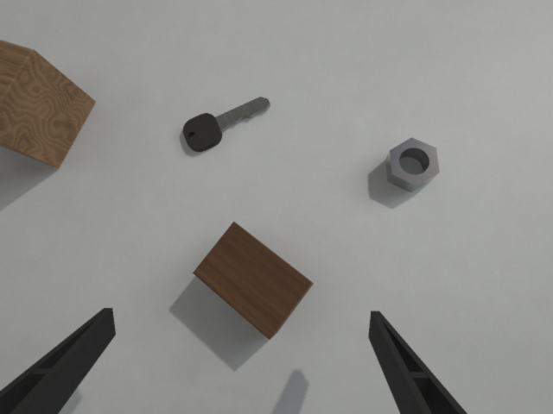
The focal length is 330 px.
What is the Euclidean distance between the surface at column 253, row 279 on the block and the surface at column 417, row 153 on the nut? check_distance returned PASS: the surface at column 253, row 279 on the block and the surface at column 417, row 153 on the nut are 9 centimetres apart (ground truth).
9 centimetres
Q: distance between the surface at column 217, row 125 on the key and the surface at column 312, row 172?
Around 5.4 centimetres
